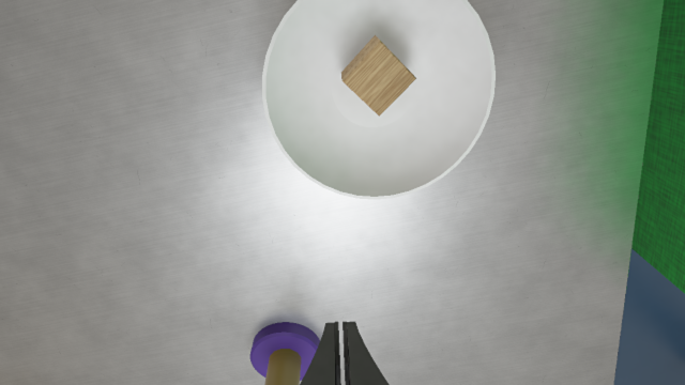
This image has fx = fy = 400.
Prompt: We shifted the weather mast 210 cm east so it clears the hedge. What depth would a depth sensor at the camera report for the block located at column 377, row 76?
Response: 32.2 cm

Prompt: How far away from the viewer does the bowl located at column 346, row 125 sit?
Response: 38.4 cm

